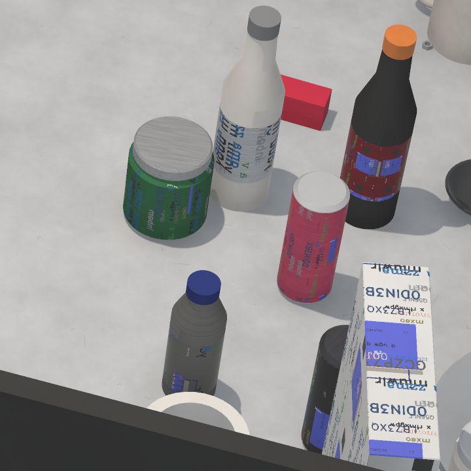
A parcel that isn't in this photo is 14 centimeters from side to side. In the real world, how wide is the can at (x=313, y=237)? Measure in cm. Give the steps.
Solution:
Distance from the camera ≈ 242.4 cm
Edge pixels: (285, 232), (340, 242)
Size in the image = sqrt((340 - 285)^2 + (242 - 232)^2) = 56 px
Focal length ≈ 2600 px
Actual size = distance from the camera * size in the image / focal length = 242.4 * 56 / 2600 = 5.2 cm
